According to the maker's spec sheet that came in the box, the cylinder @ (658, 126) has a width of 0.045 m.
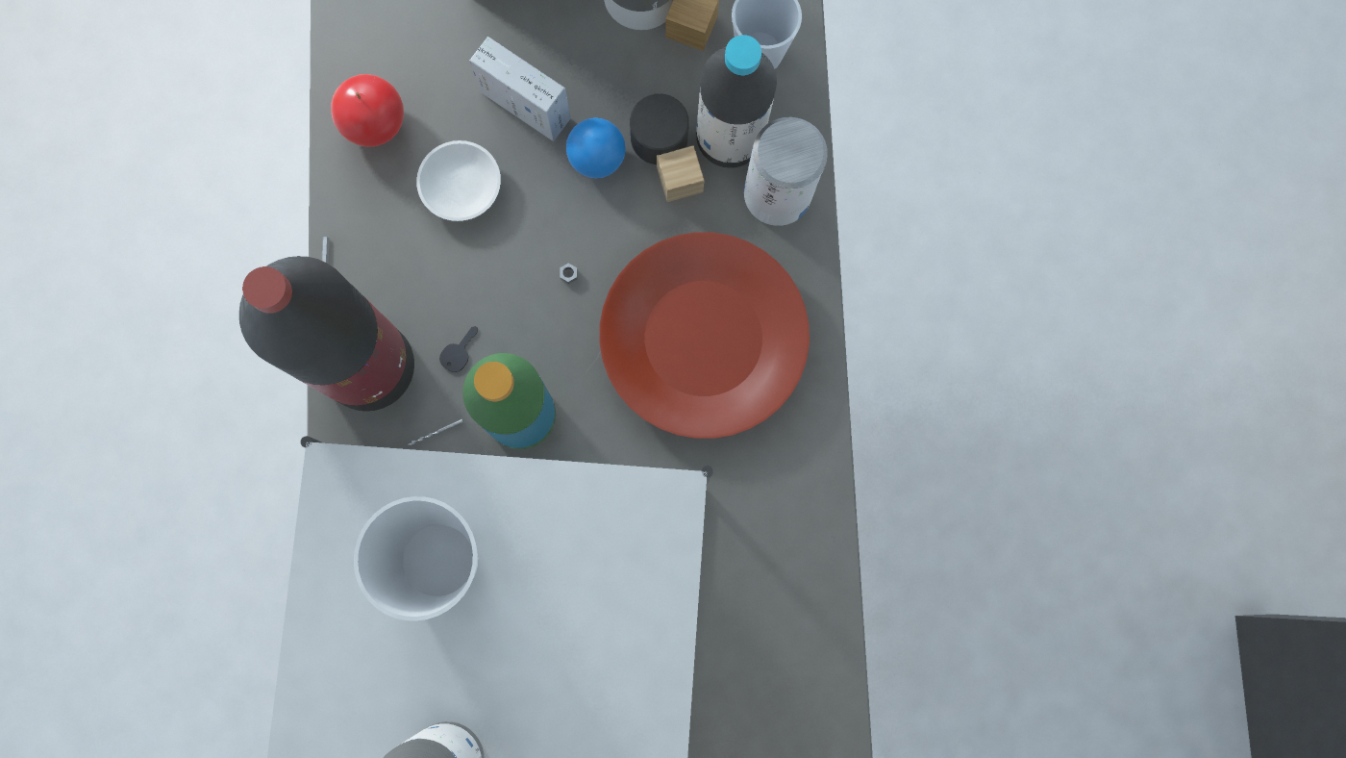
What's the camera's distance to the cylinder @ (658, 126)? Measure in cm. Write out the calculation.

True size: about 4.5 cm (from the question)
Edges: (630, 128), (687, 128)
Apparent size = 687 - 630 = 57 px
Focal length: about 1220 px
Depth = focal length * true size / apparent size = 1220 * 4.5 / 57 = 96.3 cm
